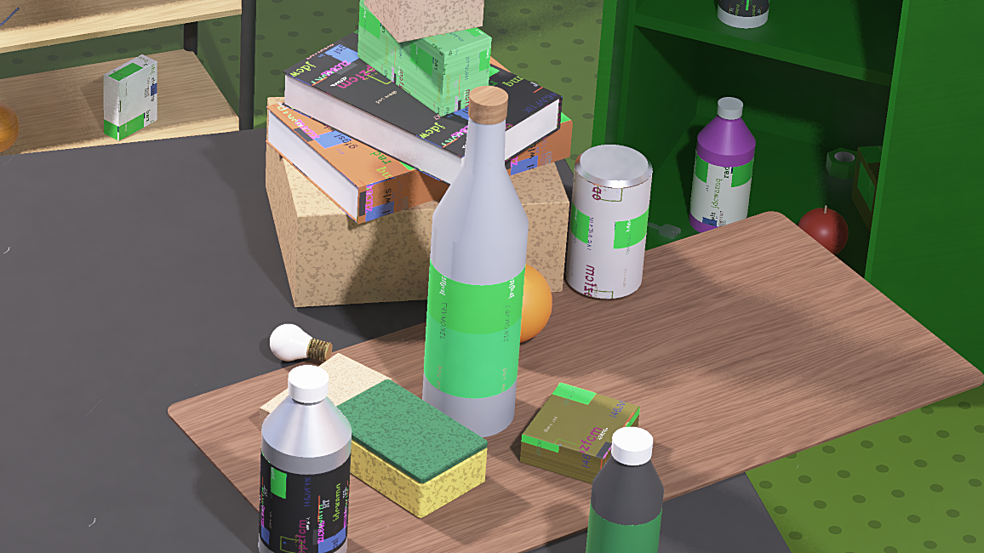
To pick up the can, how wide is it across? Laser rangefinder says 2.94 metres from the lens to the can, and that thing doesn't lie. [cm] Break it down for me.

Distance = 294.0 cm (as stated)
Opposite edges: (570, 218), (646, 226)
Size in the image = sqrt((646 - 570)^2 + (226 - 218)^2) = 76 px
Focal length ≈ 3460 px
Actual size = distance * size in the image / focal length = 294.0 * 76 / 3460 = 6.5 cm
